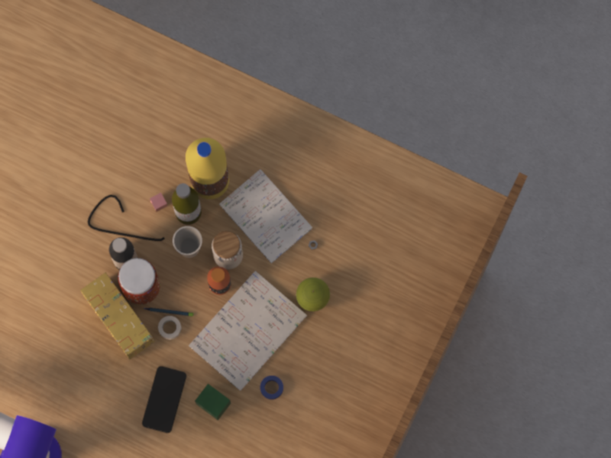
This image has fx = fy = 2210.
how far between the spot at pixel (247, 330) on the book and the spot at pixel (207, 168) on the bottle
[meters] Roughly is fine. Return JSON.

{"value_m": 0.4}

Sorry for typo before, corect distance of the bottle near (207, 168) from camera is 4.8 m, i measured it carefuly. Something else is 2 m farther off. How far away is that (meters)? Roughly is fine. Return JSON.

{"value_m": 6.8}

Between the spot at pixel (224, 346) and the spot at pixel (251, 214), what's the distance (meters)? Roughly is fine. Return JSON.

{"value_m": 0.3}

